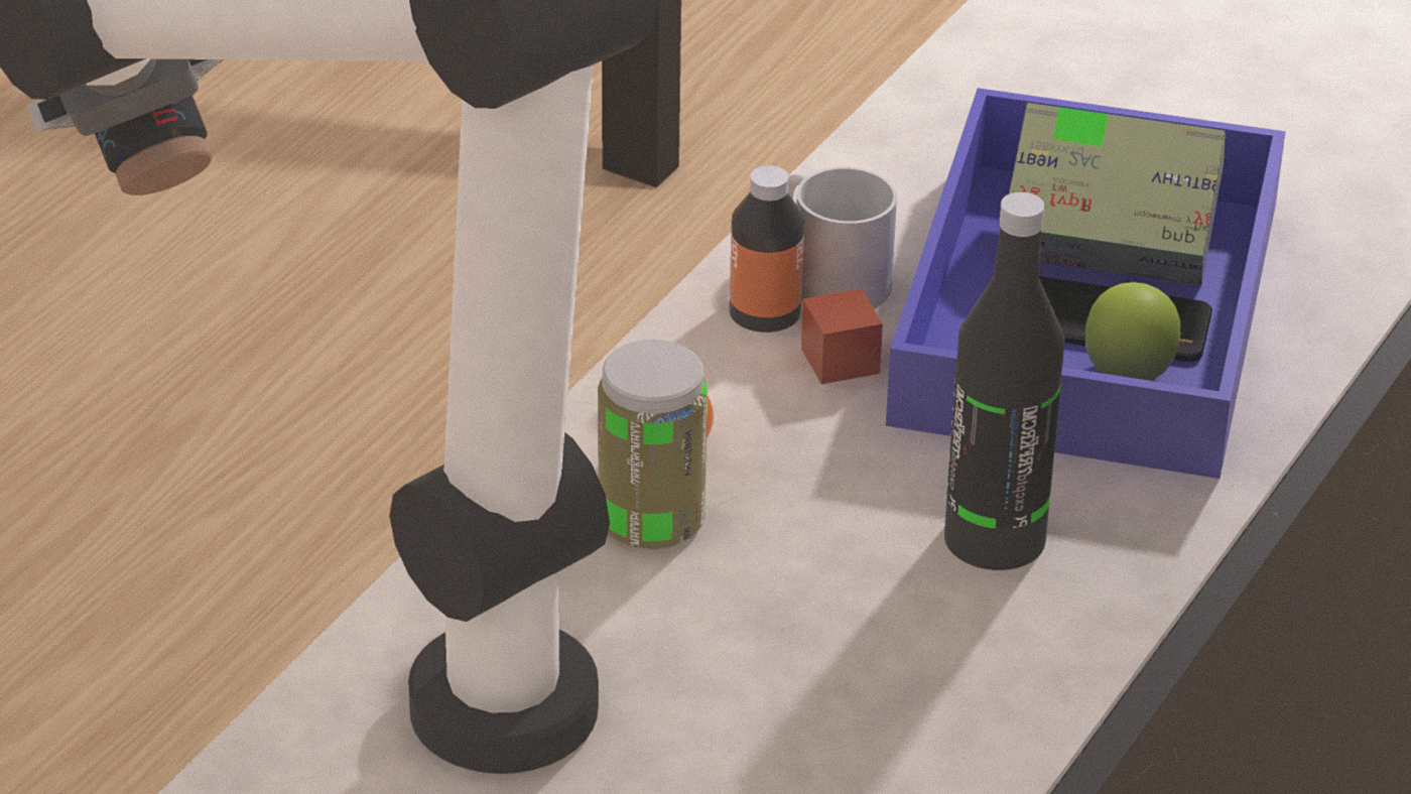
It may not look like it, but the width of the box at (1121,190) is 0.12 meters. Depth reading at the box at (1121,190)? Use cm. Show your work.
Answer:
Actual size ≈ 12.0 cm (given)
Opposite edges: (1012, 178), (1215, 208)
Size in pixels = √((1215 - 1012)² + (208 - 178)²) = 205 px
Focal length ≈ 3660 px
Distance from the camera = focal length × actual size / size in pixels = 3660 × 12.0 / 205 = 214.2 cm
